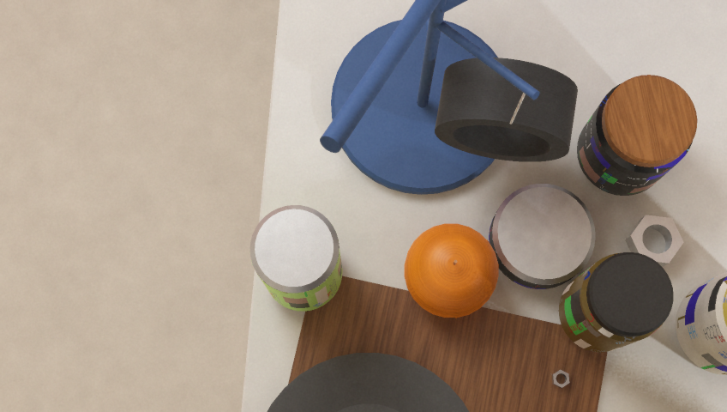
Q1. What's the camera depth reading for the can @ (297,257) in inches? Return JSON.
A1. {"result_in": 31.8}

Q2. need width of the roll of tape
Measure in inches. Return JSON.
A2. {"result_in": 4}

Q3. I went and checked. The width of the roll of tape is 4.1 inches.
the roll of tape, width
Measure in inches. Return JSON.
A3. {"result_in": 4.1}

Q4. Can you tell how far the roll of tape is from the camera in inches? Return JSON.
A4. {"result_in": 32.5}

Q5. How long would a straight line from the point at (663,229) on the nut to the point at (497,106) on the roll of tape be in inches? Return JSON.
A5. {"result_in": 9}

